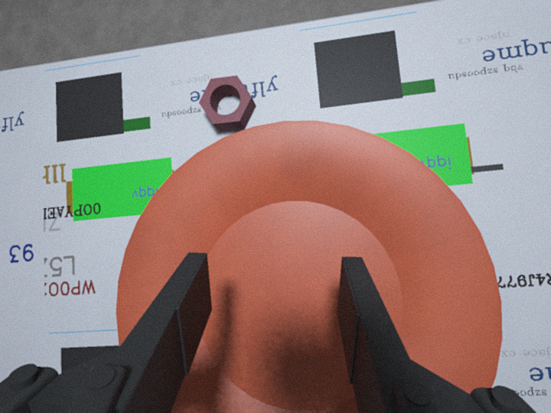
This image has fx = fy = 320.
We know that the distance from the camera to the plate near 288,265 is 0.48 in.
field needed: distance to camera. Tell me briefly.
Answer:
Roughly 7 in. The 0.48 in figure must have the wrong number or unit.
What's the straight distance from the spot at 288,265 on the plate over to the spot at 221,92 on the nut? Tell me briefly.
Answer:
About 4 in.
